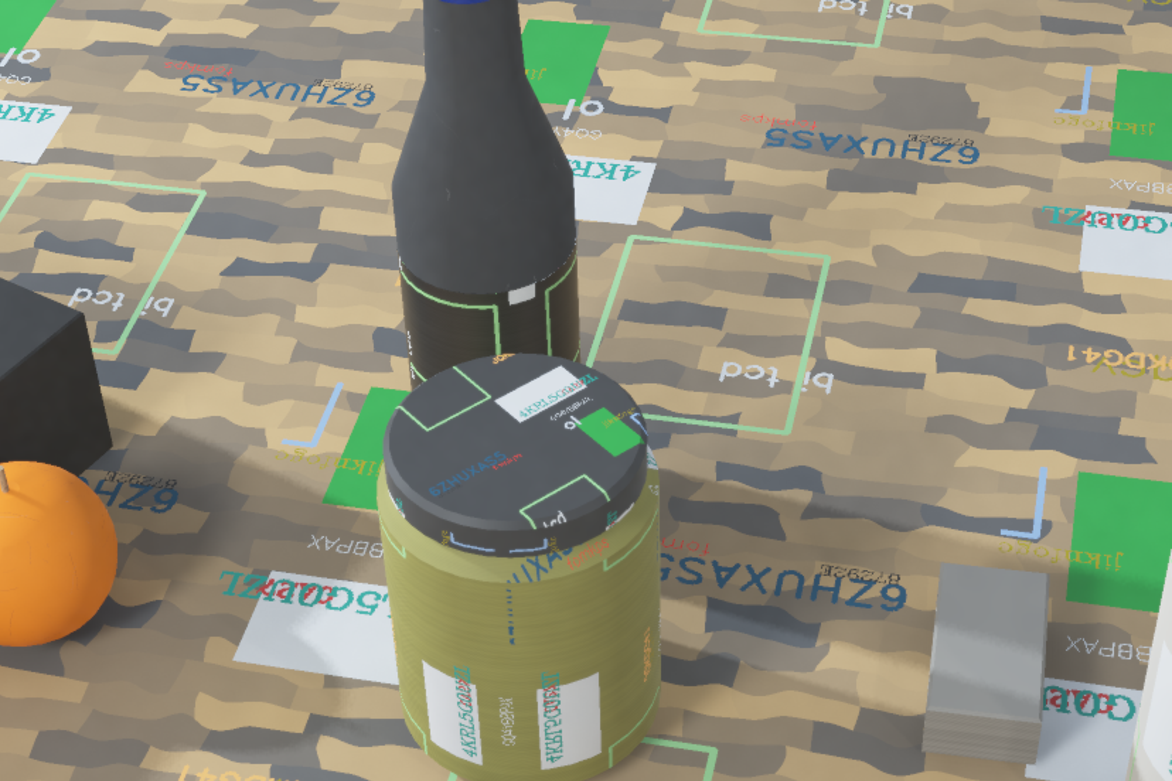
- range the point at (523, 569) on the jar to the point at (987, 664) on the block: 17 centimeters
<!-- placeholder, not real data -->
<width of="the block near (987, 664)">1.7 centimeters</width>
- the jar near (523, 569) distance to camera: 69.3 centimeters
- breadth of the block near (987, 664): 3.5 centimeters
